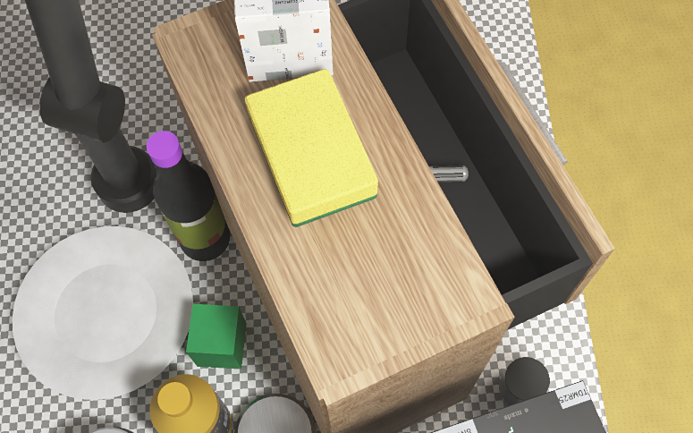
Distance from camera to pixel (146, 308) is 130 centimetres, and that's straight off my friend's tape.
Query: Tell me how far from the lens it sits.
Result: 130 centimetres
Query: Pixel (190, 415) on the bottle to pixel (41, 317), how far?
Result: about 35.7 centimetres
